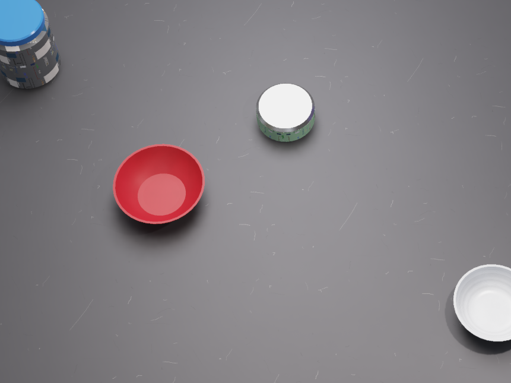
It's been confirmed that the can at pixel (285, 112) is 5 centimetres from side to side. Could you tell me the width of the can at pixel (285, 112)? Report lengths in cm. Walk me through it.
True span: about 5.0 cm (your figure)
There's nothing to calculate: the width is 5.0 cm.
